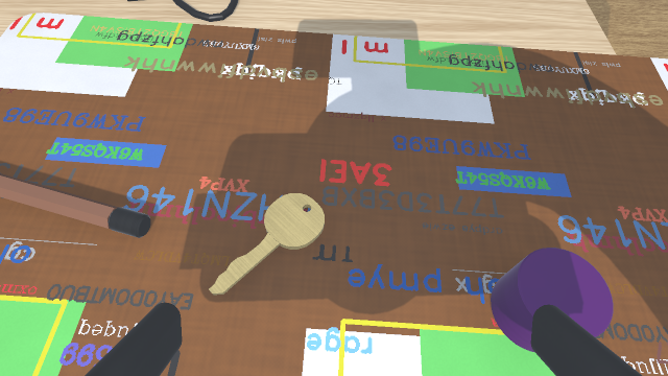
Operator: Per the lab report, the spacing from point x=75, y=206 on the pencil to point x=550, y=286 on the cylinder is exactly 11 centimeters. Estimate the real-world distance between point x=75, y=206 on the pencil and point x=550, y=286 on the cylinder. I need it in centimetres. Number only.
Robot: 11
